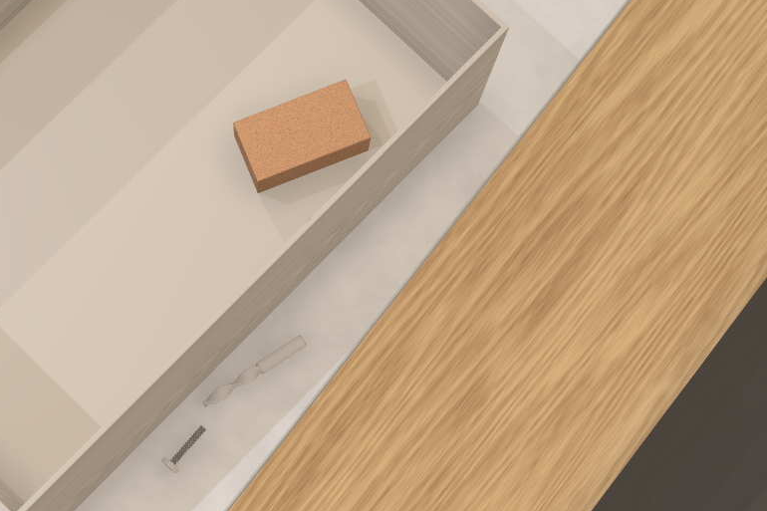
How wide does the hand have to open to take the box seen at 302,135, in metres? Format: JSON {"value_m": 0.07}
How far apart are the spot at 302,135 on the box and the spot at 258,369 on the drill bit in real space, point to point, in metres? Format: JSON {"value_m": 0.23}
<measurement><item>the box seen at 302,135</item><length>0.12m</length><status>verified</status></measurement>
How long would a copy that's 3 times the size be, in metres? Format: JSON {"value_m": 0.36}
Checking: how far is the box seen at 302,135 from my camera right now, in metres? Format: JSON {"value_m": 1.61}
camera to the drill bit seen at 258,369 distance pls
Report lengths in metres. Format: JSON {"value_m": 1.61}
